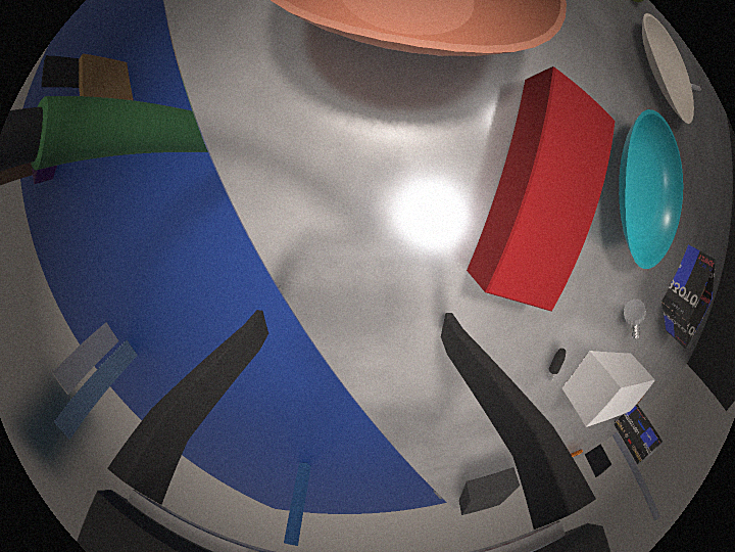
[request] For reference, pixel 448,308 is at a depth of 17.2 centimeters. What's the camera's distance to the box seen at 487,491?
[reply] 30.3 centimeters
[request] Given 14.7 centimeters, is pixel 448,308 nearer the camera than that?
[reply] no
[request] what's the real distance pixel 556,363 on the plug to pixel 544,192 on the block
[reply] 18.6 centimeters
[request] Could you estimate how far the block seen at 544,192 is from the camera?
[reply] 10.2 centimeters
